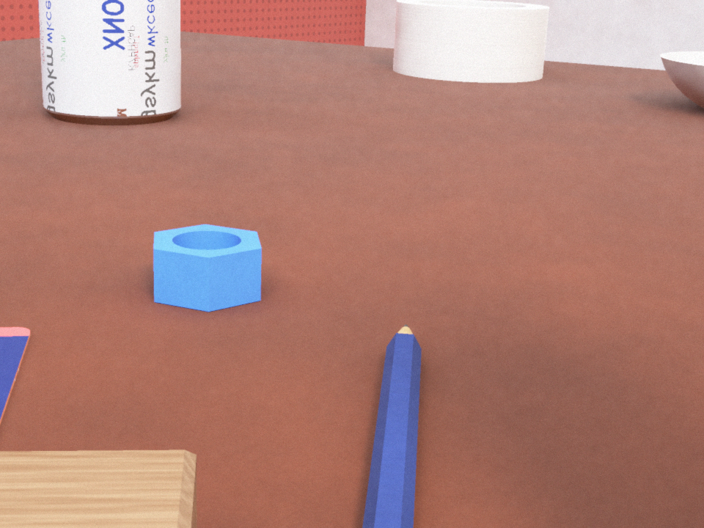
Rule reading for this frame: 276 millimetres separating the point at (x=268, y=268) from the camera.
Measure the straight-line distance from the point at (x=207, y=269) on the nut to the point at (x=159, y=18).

264 millimetres

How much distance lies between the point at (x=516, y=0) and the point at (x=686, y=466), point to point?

4072 millimetres

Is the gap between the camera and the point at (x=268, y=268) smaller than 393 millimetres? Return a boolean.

true

